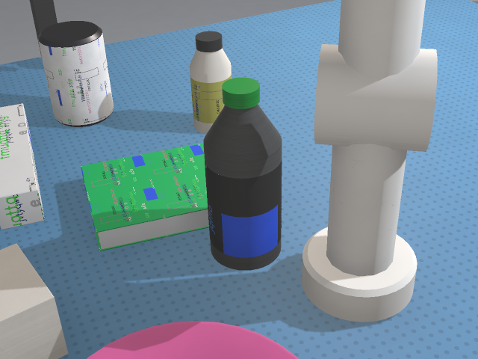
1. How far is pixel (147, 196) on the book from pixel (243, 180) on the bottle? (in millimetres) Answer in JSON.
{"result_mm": 147}
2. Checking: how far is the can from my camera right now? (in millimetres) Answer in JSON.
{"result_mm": 778}
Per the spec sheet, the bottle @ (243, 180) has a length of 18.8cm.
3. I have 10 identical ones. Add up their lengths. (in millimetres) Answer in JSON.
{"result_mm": 1880}
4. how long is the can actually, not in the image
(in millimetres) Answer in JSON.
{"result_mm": 138}
